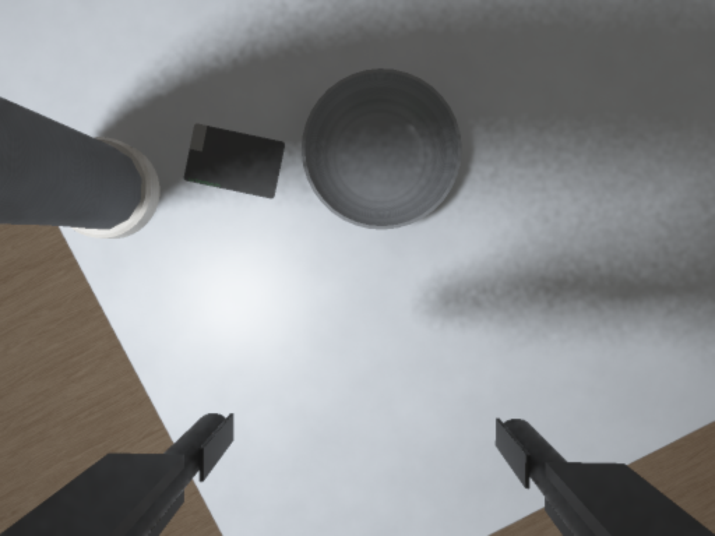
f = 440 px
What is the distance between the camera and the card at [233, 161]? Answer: 0.403 m, roughly.
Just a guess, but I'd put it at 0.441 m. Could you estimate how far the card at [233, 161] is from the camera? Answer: 0.403 m or so.
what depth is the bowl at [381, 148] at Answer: Roughly 0.399 m.
